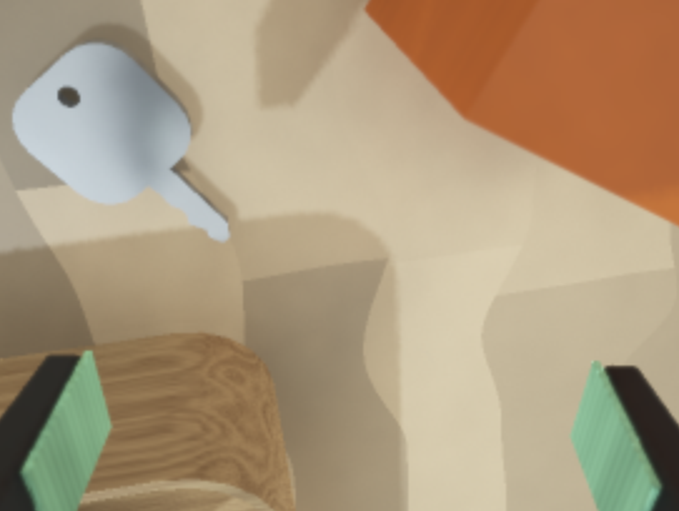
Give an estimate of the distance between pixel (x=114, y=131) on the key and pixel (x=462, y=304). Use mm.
91

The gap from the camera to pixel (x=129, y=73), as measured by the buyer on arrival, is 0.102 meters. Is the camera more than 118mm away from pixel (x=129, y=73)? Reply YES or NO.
NO

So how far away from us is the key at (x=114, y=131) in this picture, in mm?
107

